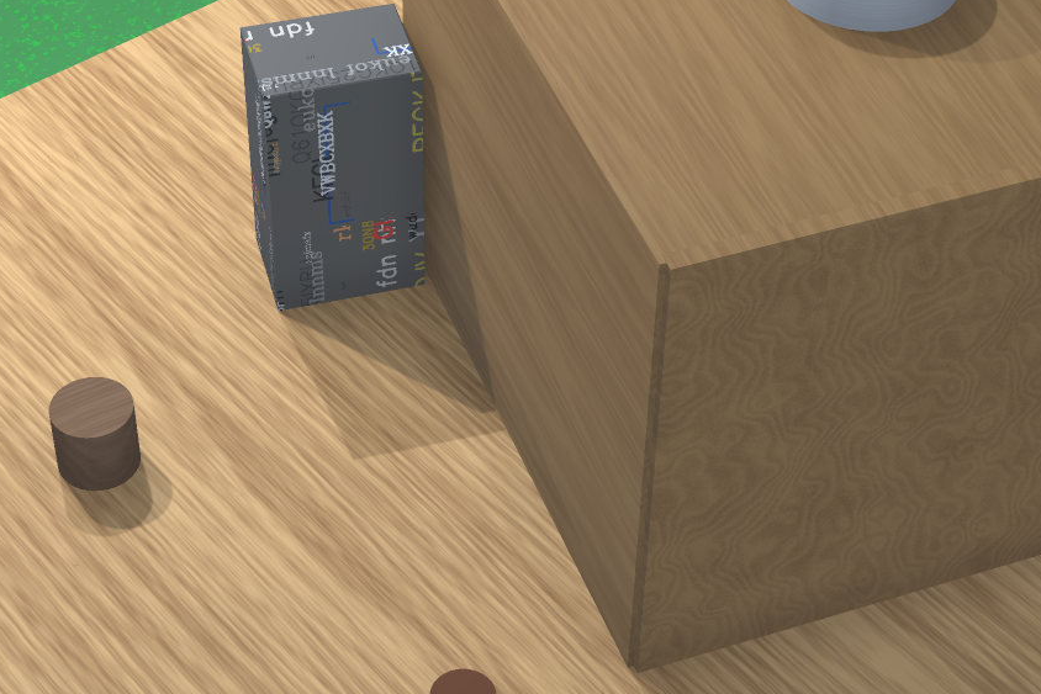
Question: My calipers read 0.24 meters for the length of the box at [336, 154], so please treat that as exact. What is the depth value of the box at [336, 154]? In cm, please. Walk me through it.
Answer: Real size = 24.0 cm, as given
Edge pixels: (327, 13), (349, 297)
Size in the image = √((349 - 327)² + (297 - 13)²) = 285 px
Focal length ≈ 2440 px
Distance from the camera = focal length × real size / size in the image = 2440 × 24.0 / 285 = 205.5 cm
